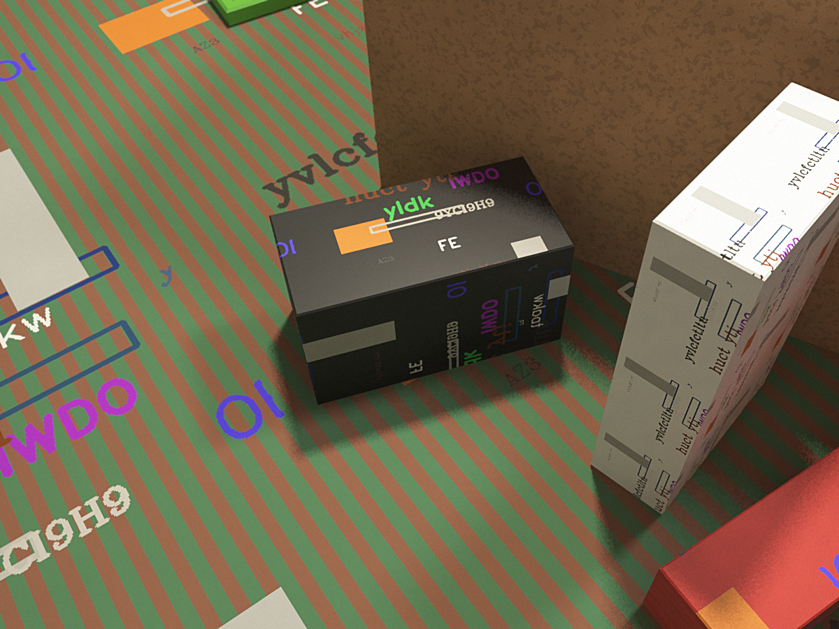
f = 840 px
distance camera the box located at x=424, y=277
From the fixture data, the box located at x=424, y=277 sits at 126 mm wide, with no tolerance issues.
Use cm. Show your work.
Actual span = 12.6 cm (given)
Edge pixels: (293, 310), (569, 237)
Span in pixels = sqrt((569 - 293)^2 + (310 - 237)^2) = 285 px
Distance from the camera = focal length * actual span / span in pixels = 840 * 12.6 / 285 = 37.1 cm
